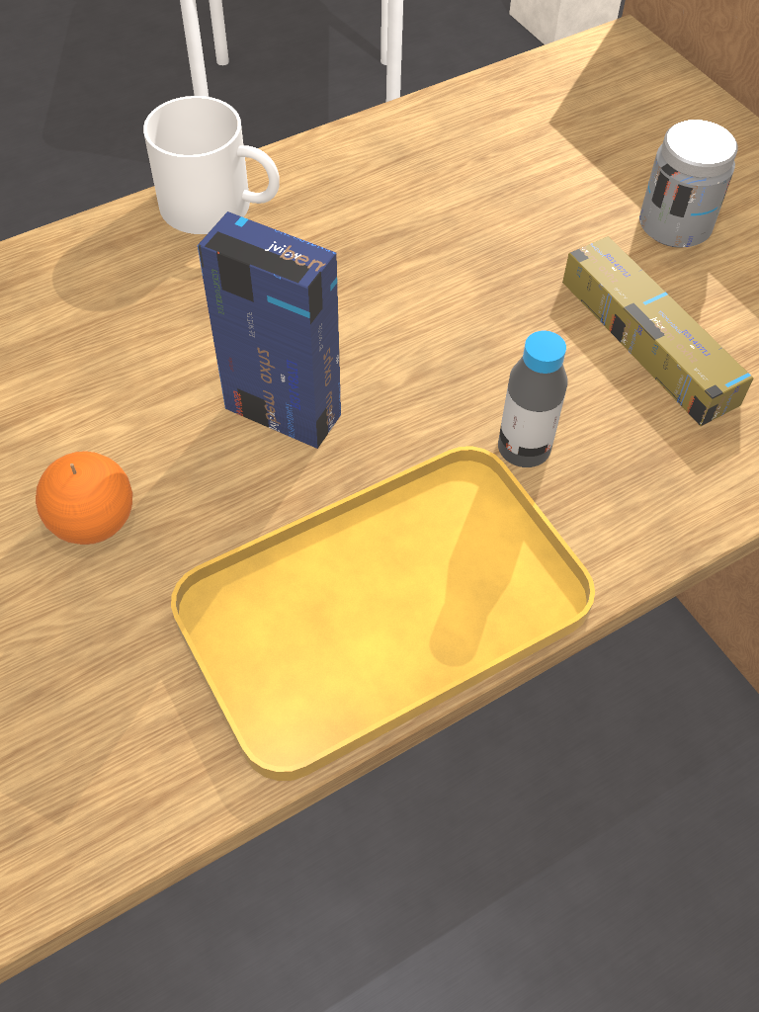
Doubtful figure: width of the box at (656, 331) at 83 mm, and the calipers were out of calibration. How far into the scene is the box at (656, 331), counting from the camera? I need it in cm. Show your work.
Real size ≈ 5.6 cm
Edges: (630, 353), (678, 305)
Size in the image = √((678 - 630)² + (353 - 305)²) = 68 px
Focal length ≈ 1060 px
Depth = focal length · real size / size in the image = 1060 · 5.6 / 68 = 87.3 cm
